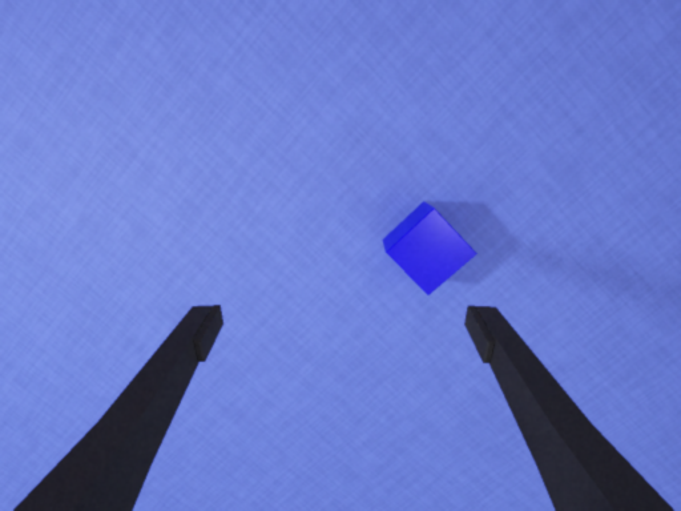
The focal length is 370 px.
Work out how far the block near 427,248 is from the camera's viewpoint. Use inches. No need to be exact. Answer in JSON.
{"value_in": 8}
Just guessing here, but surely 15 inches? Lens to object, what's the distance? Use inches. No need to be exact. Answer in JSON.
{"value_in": 8}
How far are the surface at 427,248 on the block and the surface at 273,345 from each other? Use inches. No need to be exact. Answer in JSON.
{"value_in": 6}
